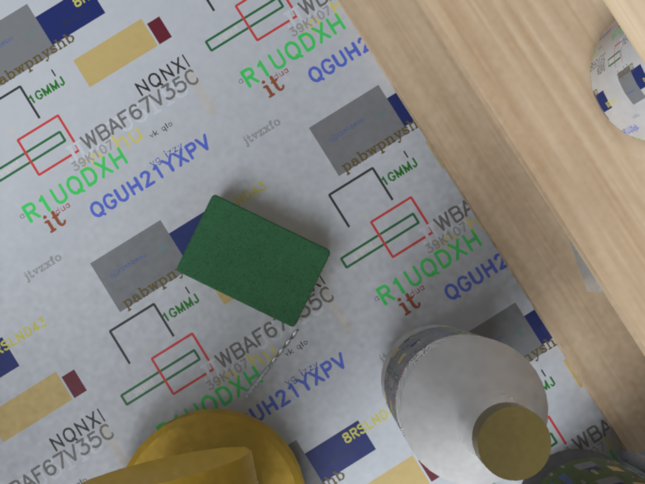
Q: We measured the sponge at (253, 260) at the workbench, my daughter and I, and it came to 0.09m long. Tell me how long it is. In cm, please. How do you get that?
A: Physical span = 9.0 cm (from the question)
Answer: 9.0 cm
